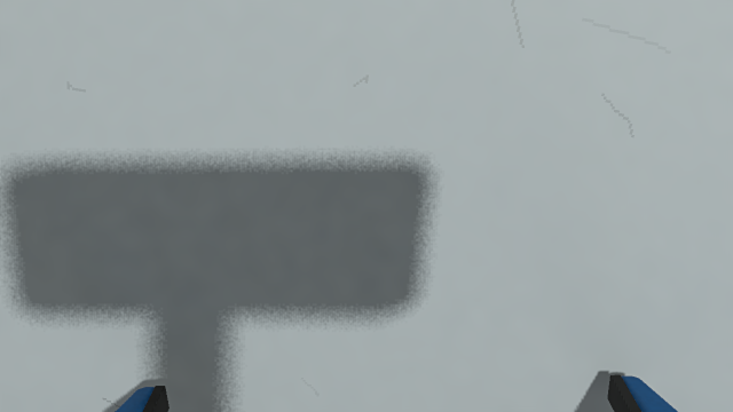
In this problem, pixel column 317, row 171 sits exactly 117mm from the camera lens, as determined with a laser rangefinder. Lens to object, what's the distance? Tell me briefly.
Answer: The camera sees pixel column 317, row 171 at a depth of 117mm.
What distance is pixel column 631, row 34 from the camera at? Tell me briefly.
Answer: The distance from the camera to pixel column 631, row 34 is 105mm.
